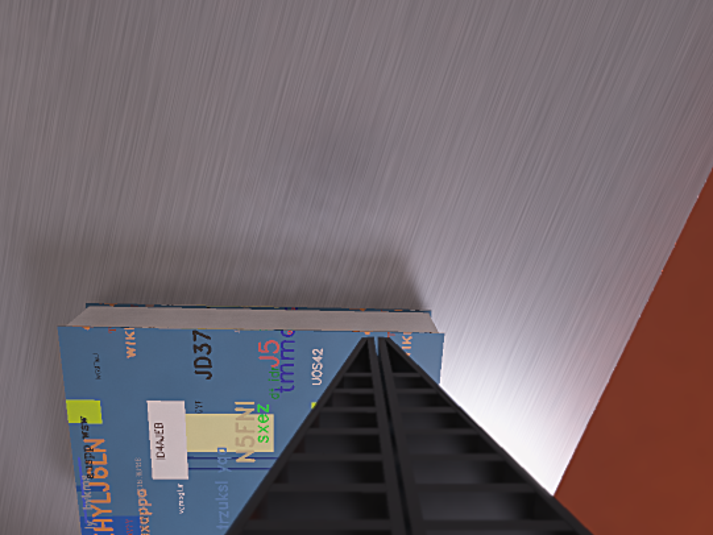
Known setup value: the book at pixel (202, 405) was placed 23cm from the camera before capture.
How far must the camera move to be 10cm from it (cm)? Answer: 13cm
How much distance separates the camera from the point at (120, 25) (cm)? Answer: 20.6cm
